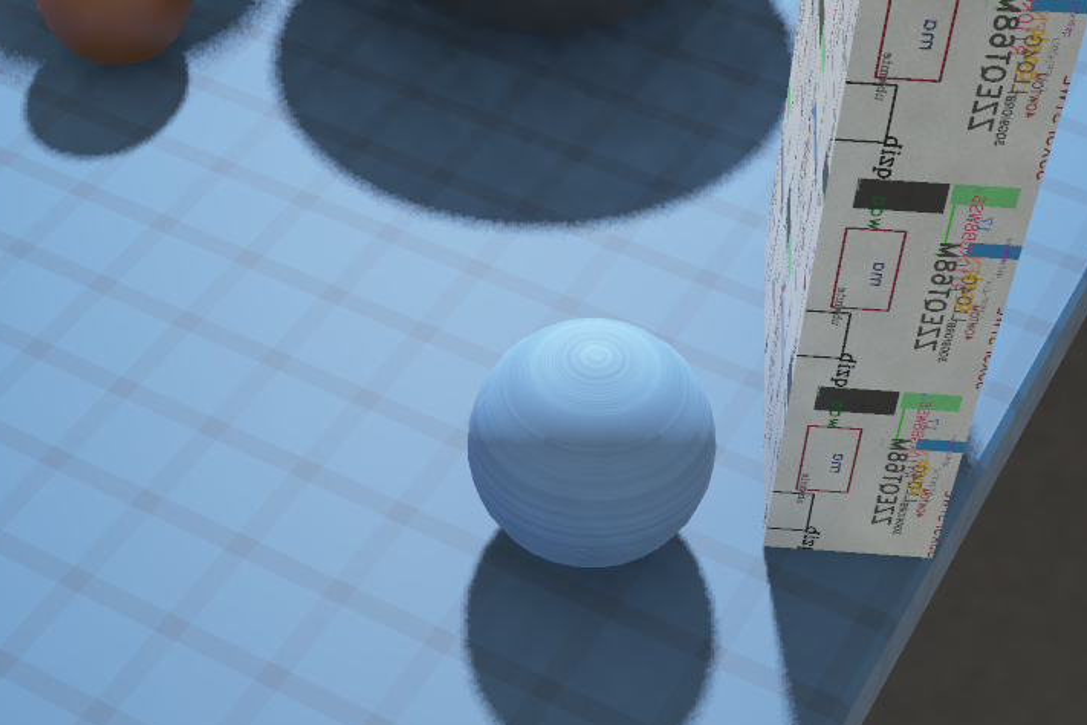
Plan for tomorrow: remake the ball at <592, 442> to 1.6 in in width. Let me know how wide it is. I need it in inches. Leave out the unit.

2

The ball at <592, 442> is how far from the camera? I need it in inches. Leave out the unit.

15

